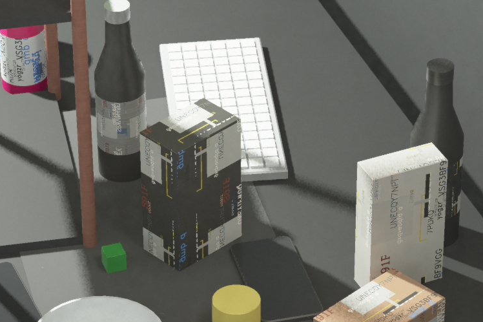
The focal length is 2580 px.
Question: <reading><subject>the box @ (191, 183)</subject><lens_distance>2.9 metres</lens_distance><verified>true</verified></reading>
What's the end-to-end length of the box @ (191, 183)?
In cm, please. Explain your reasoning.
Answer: Depth ≈ 290.0 cm, as given
Endpoints: (189, 105), (194, 262)
Span in pixels = √((194 − 189)² + (262 − 105)²) = 157 px
True span = depth × span in pixels / focal length = 290.0 × 157 / 2580 = 17.6 cm
